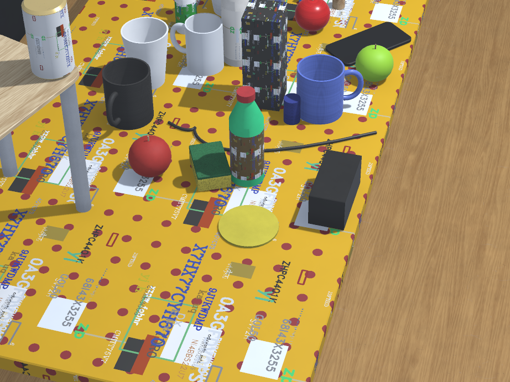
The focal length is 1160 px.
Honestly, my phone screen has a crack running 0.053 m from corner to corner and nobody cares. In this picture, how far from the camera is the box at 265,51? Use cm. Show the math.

Real span ≈ 20.3 cm
Edges: (263, 109), (264, 0)
Span in pixels = √((264 - 263)² + (109 - 0)²) = 109 px
Depth = focal length × real span / span in pixels = 1160 × 20.3 / 109 = 216.0 cm
